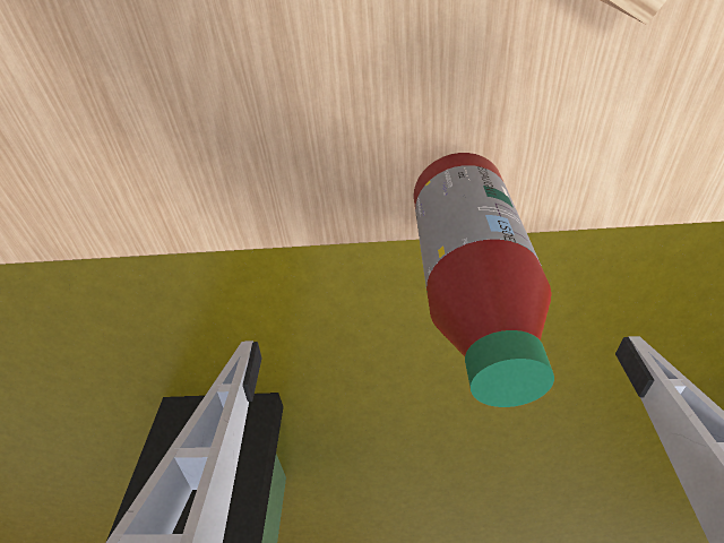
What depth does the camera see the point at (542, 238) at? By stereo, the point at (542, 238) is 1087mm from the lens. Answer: 1087mm
